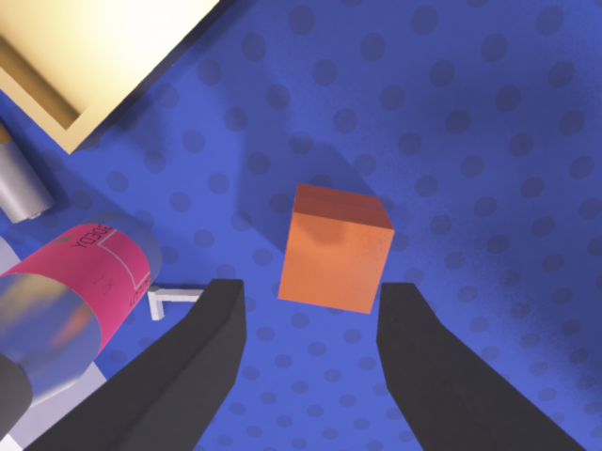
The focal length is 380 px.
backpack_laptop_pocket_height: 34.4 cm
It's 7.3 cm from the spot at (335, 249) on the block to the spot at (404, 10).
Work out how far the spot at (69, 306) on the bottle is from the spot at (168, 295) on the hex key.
5.2 cm.
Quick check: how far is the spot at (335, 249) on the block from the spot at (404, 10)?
7.3 cm.
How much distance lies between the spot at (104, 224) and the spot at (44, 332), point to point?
4.8 cm.
